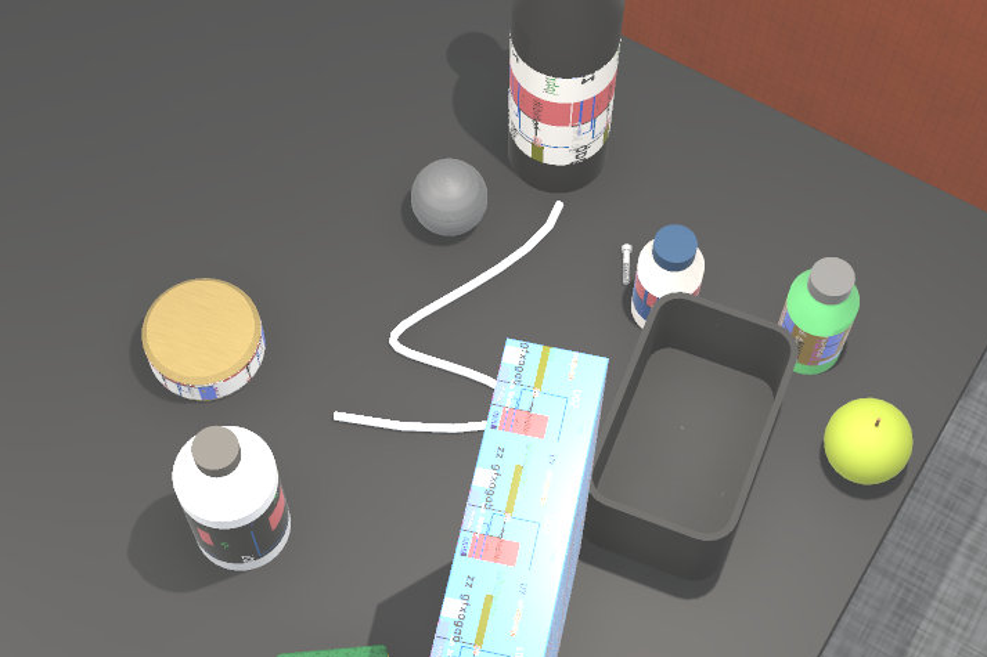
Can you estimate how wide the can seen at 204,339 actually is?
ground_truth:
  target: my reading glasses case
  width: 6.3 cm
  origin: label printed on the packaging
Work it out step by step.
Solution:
Depth ≈ 125.2 cm
Edge pixels: (147, 358), (260, 320)
Span in pixels = sqrt((260 - 147)^2 + (358 - 320)^2) = 119 px
Focal length ≈ 1770 px
Physical span = depth * span in pixels / focal length = 125.2 * 119 / 1770 = 8.4 cm
